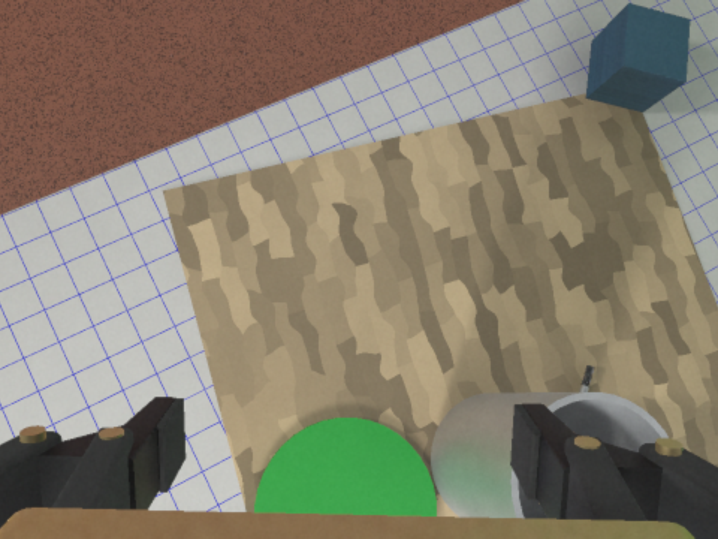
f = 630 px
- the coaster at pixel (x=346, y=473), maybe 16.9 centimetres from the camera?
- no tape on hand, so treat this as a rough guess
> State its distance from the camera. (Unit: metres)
0.35 meters
